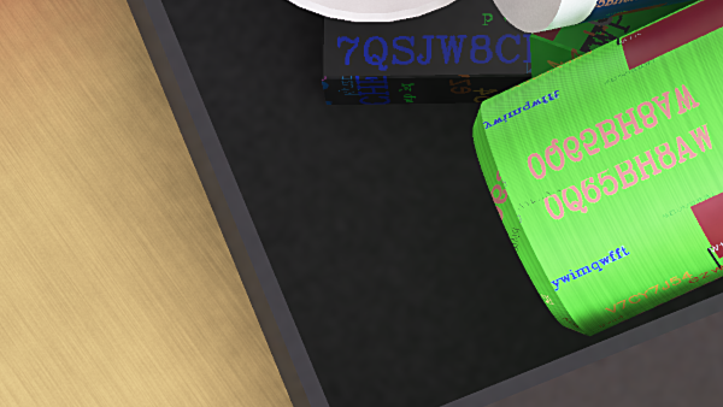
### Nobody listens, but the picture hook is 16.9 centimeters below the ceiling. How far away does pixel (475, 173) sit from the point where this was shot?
140.7 centimeters

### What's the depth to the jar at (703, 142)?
119.3 centimeters

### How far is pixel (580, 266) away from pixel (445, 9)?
21.9 centimeters

